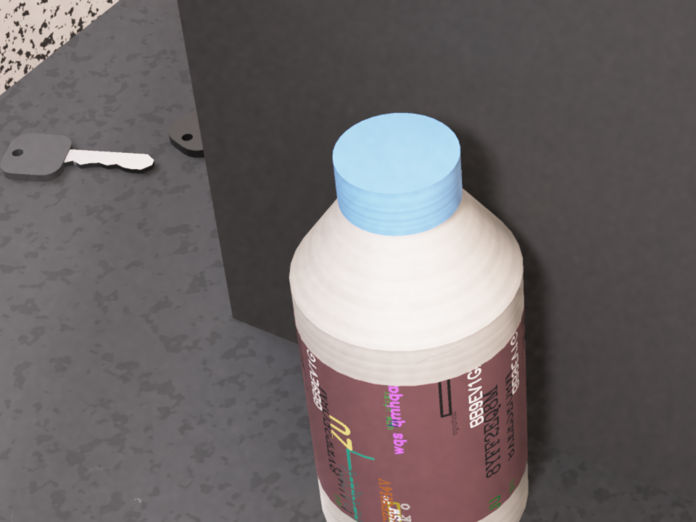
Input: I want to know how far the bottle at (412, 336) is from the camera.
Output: 426 mm or so.
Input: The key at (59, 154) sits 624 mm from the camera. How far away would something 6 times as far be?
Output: Going by the figure you gave, it's 3744 mm.
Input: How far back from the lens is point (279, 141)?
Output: 494 mm.
